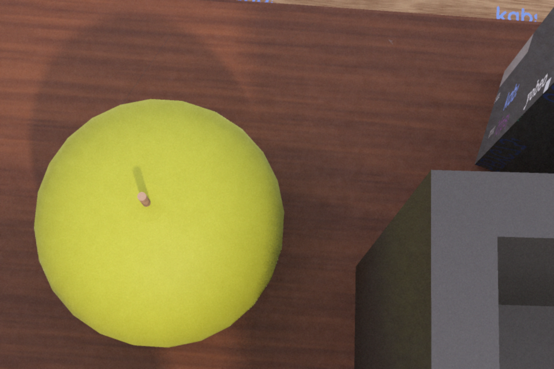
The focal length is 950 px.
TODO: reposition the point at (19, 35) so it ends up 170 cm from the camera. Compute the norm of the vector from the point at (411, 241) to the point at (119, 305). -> 11 cm.
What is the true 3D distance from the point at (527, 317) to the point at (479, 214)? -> 17.5 cm.
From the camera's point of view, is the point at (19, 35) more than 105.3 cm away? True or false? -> False.
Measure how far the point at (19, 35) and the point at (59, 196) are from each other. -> 10.6 cm.
